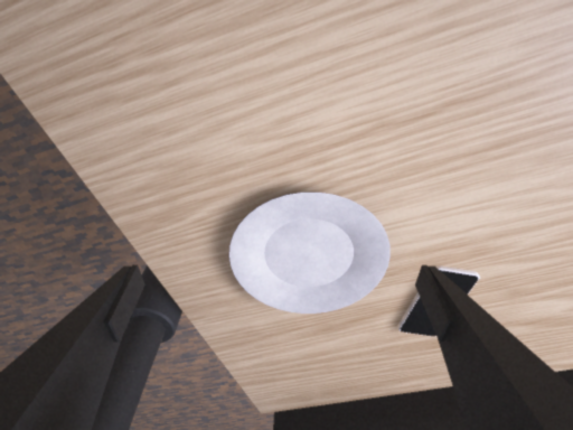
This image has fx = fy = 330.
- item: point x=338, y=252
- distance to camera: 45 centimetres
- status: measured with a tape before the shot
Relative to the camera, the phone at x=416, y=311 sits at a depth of 51 centimetres.
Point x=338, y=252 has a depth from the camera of 45 centimetres.
